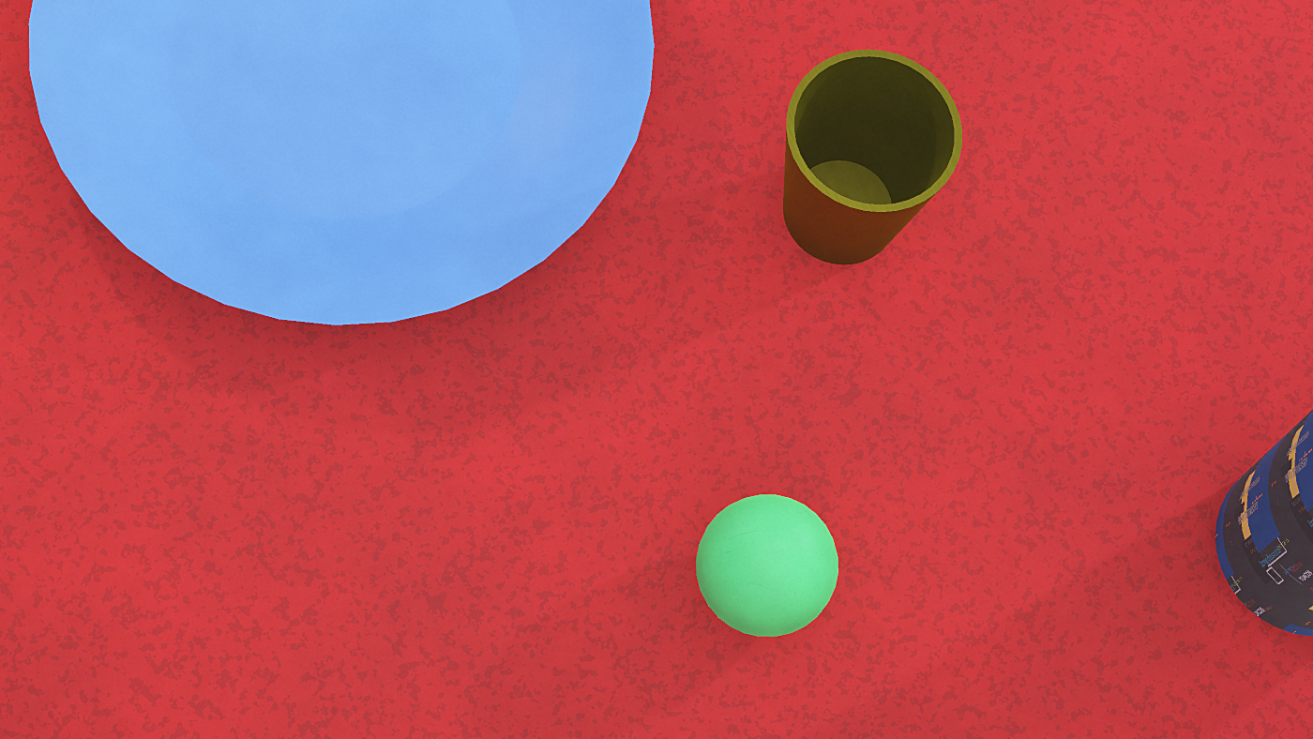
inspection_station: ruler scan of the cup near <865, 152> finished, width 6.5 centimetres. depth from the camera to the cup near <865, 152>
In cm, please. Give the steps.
True size = 6.5 cm (from the question)
Edge pixels: (785, 154), (957, 161)
Size in the image = sqrt((957 - 785)**2 + (161 - 154)**2) = 172 px
Focal length ~ 2560 px
Depth = focal length * true size / size in the image = 2560 * 6.5 / 172 = 96.7 cm
